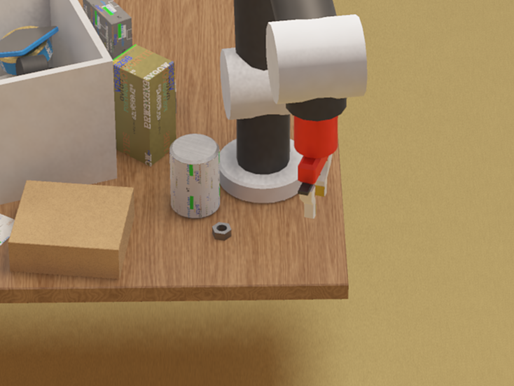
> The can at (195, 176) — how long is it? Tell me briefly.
Somewhere around 0.13 m.
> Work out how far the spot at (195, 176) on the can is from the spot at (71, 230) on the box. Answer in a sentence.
They're about 0.2 m apart.
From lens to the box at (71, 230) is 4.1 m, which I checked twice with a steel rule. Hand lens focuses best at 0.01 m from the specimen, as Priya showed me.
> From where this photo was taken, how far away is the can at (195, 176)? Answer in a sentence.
The camera is 4.16 m from the can at (195, 176).
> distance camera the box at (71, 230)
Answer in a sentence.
The camera is 4.1 m from the box at (71, 230).
